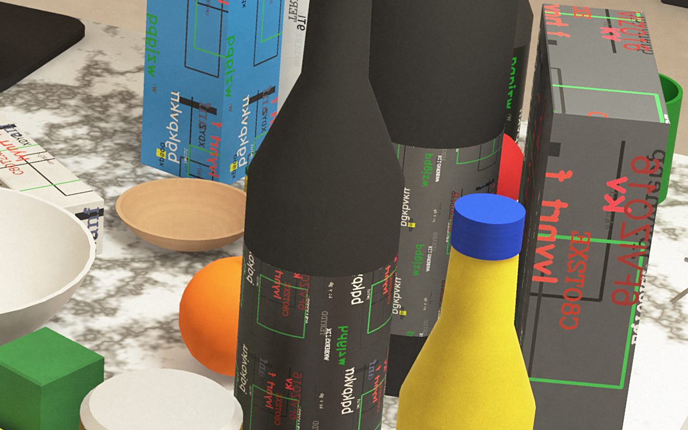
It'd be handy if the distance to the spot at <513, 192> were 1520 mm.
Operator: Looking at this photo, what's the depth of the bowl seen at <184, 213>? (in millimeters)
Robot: 1379
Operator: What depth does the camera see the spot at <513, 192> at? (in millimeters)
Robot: 1395
